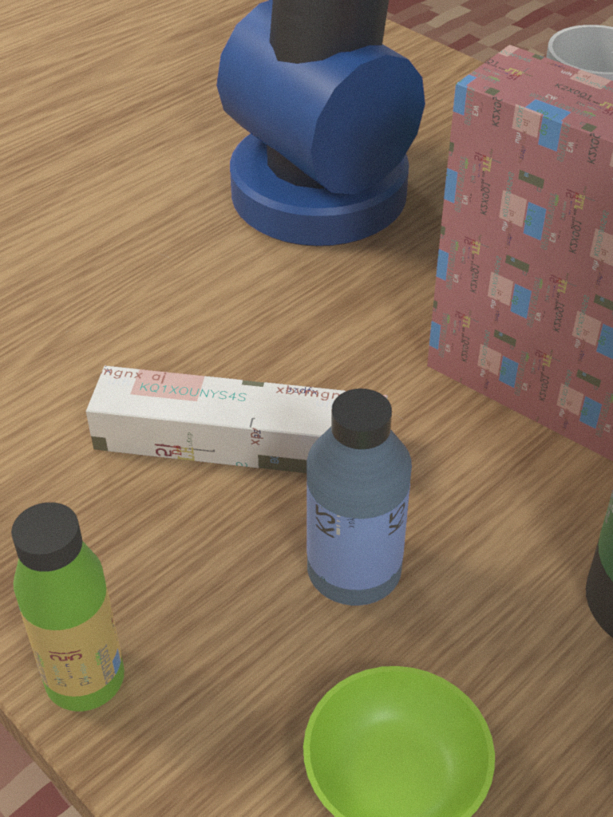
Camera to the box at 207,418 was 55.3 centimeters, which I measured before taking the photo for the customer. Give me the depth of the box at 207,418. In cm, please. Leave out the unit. 55.3
